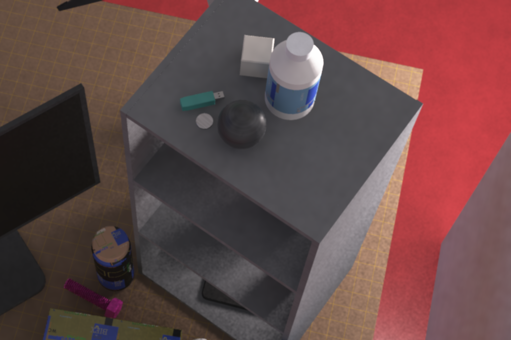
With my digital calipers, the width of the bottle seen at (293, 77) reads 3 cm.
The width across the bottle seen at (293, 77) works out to 3 cm.
